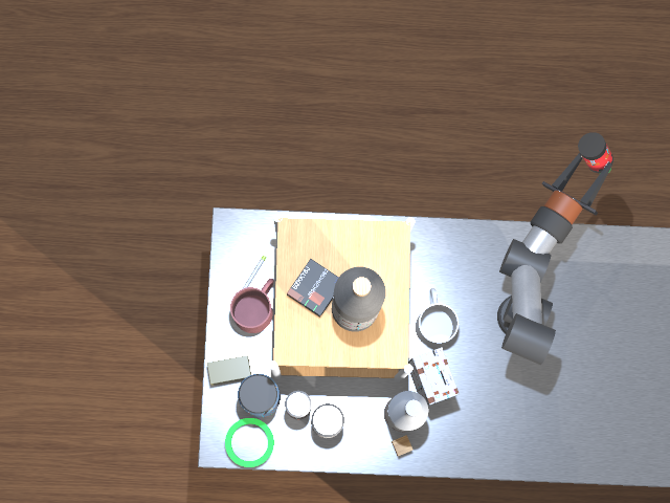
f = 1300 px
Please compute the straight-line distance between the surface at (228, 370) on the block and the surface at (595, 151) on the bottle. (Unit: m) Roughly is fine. 0.9 m
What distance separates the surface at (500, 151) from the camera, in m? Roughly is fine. 3.6 m
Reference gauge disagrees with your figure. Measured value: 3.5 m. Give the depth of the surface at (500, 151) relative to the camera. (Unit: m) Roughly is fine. 3.5 m
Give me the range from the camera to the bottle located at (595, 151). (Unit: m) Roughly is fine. 2.4 m
